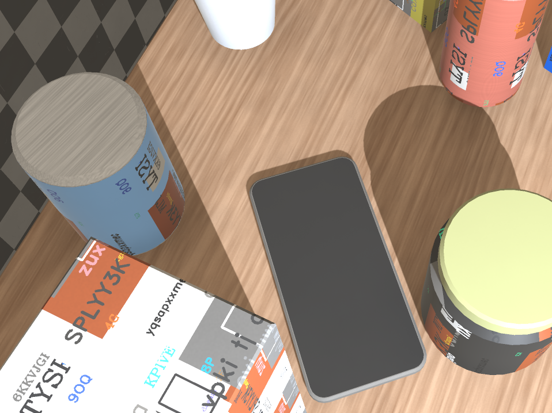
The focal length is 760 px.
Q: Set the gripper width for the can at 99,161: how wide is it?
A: About 73mm.
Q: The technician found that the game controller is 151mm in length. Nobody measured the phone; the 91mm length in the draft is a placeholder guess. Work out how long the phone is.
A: It's about 158mm long.
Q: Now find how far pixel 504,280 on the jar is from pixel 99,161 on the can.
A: approx 224mm
